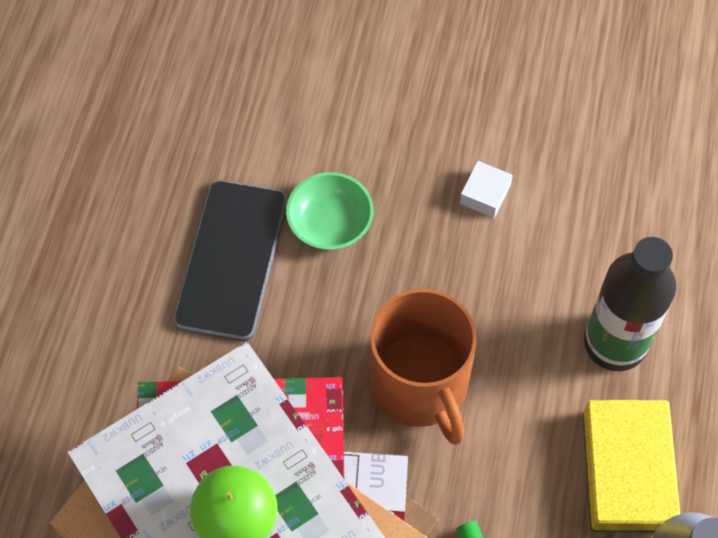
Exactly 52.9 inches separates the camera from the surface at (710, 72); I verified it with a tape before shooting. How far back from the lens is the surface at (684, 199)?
The depth is 50.4 inches.
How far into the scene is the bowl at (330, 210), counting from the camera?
The camera is 50.1 inches from the bowl at (330, 210).
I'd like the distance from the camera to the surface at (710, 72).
It's 52.9 inches away.
